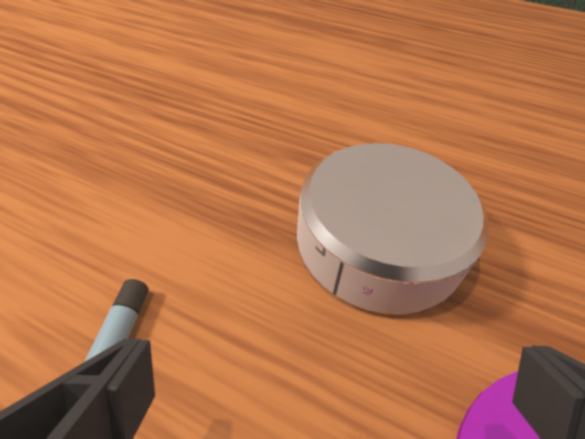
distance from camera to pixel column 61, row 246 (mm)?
181 mm
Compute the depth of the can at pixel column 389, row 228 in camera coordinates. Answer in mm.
151 mm
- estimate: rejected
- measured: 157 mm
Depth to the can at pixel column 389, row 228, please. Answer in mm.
157 mm
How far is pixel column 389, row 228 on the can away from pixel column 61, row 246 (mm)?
164 mm
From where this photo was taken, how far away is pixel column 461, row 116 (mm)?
284 mm
